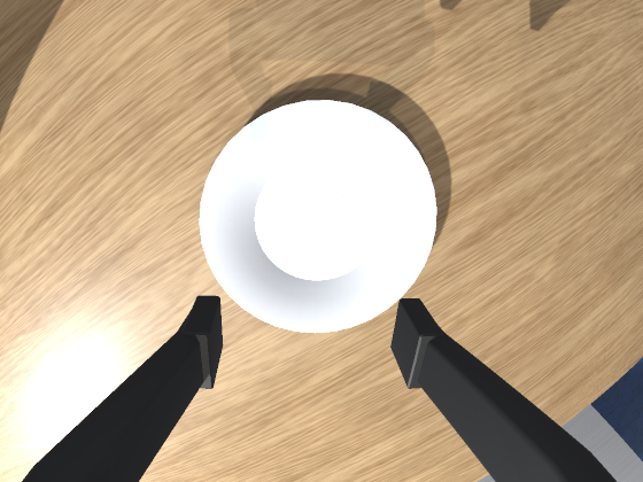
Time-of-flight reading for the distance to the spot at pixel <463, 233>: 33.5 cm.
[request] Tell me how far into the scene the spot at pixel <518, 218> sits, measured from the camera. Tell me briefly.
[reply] 33.9 cm.
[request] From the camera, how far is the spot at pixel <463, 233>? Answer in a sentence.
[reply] I'll go with the given 33.5 cm.
